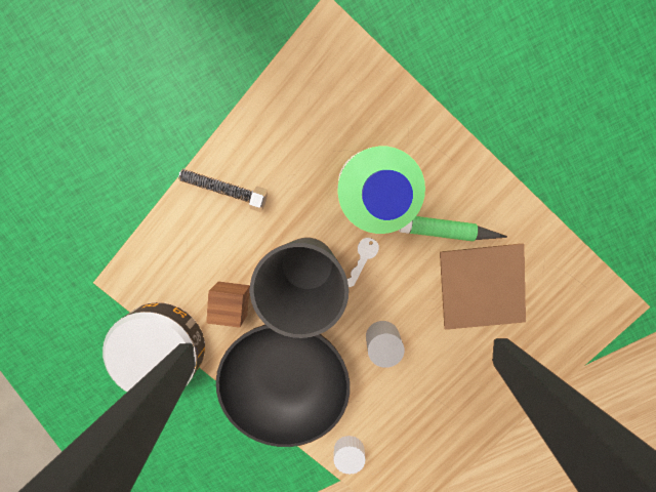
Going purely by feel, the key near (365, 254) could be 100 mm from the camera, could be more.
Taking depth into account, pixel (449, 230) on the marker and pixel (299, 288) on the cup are 144 mm apart.
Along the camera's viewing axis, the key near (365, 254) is 388 mm out.
